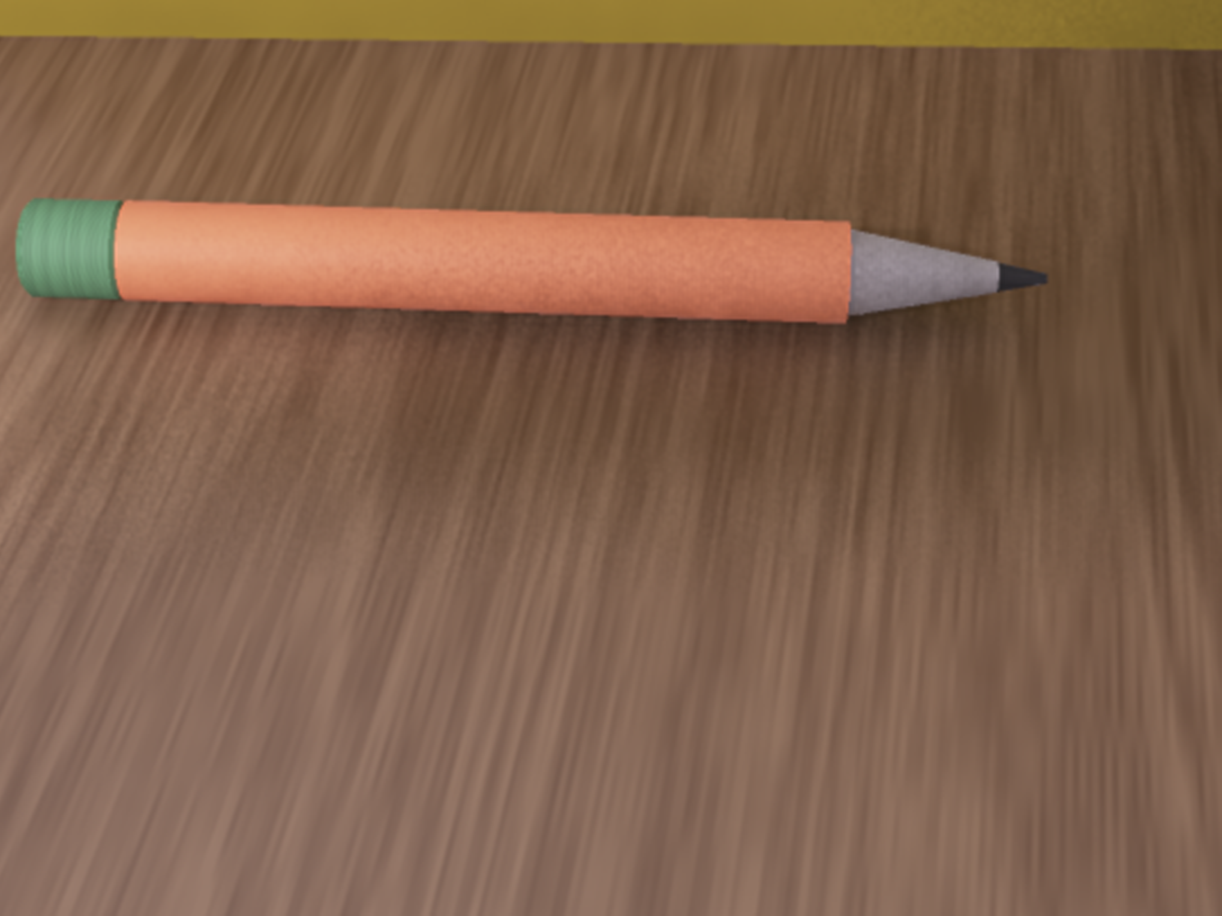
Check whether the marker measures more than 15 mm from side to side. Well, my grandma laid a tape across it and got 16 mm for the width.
yep

